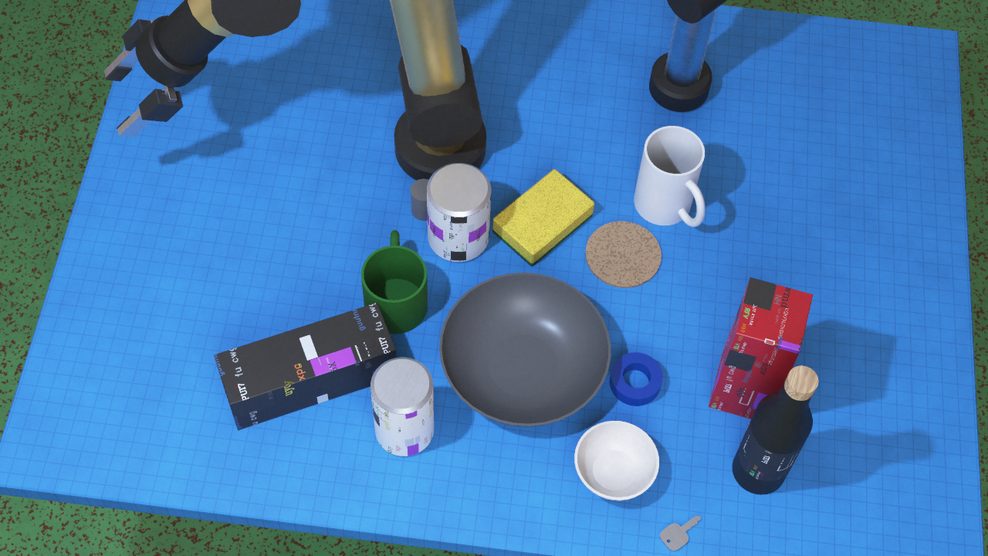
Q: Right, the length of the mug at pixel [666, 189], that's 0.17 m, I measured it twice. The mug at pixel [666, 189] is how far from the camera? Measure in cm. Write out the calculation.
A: Physical size ≈ 17.0 cm (your figure)
Edge pixels: (669, 126), (669, 225)
Size in the image = 225 − 126 = 99 px
Focal length ≈ 1450 px
Distance from the camera = focal length × physical size ÷ size in the image = 1450 × 17.0 ÷ 99 = 249.0 cm
